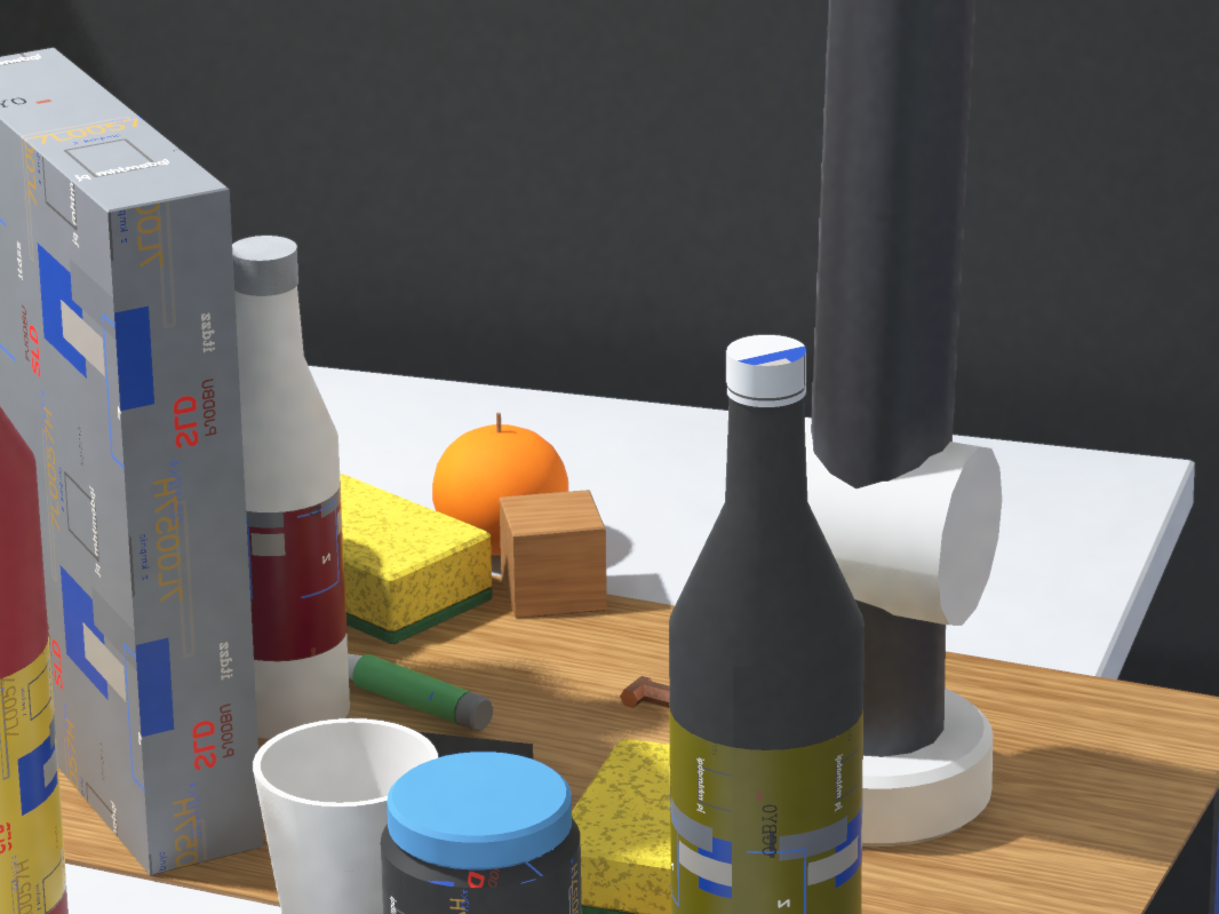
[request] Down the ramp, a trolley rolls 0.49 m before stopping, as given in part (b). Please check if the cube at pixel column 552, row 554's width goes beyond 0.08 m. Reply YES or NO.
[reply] NO
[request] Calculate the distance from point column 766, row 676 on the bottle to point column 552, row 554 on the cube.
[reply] around 0.46 m
